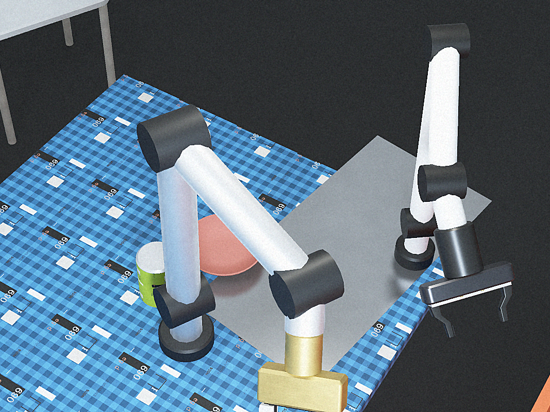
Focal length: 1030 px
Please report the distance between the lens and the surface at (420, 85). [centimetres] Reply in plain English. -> Looks like 371 cm.
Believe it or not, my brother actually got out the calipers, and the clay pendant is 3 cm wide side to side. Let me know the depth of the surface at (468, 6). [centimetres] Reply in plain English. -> The camera is 403 cm from the surface at (468, 6).
